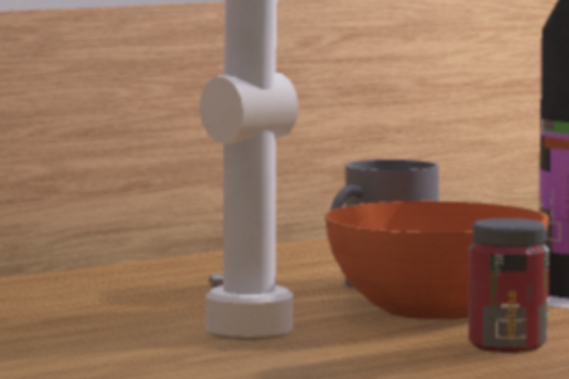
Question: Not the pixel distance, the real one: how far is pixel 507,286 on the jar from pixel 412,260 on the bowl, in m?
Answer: 0.12 m.

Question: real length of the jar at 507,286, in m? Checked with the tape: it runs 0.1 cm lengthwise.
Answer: Roughly 0.1 m. The 0.1 cm figure must have the wrong number or unit.

